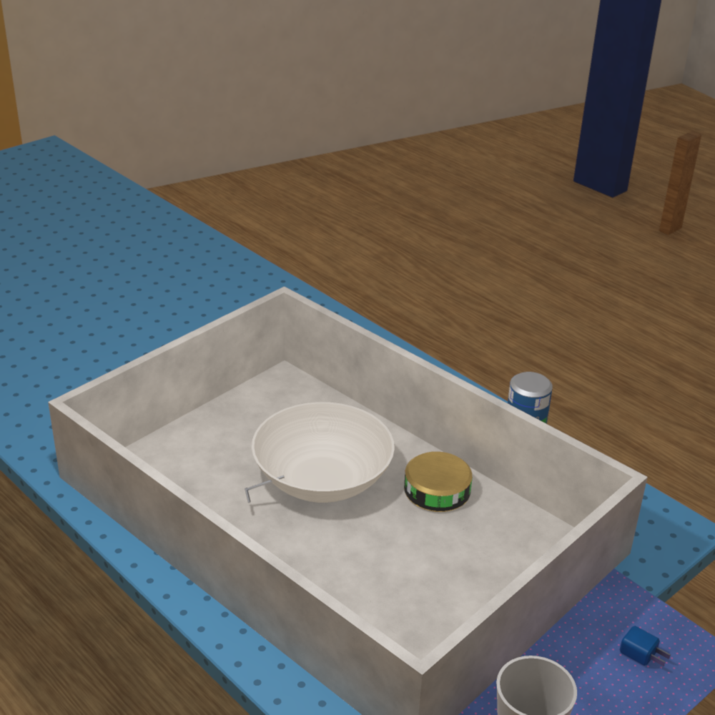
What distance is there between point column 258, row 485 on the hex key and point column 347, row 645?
Somewhere around 0.312 metres.
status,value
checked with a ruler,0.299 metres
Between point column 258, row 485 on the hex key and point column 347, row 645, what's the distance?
I'll go with the given 0.299 metres.
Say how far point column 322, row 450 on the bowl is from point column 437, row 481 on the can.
0.166 metres
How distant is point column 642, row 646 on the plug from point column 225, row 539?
0.442 metres
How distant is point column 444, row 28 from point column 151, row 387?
It comes to 2.504 metres.
